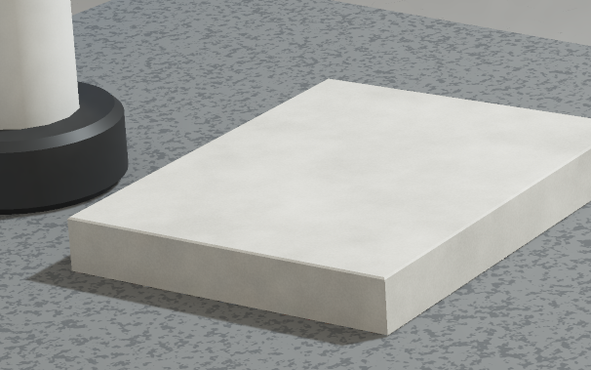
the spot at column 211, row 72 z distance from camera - 5.3ft.
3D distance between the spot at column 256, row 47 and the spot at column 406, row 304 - 1.3ft.
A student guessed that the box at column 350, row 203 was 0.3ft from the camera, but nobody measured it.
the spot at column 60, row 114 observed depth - 4.7ft.
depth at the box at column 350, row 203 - 4.4ft.
